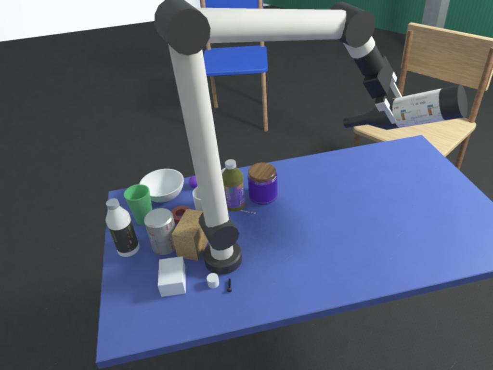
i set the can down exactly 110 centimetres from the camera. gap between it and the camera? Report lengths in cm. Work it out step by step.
Distance = 110.0 cm (as stated)
There's nothing to calculate: the depth is 110.0 cm.
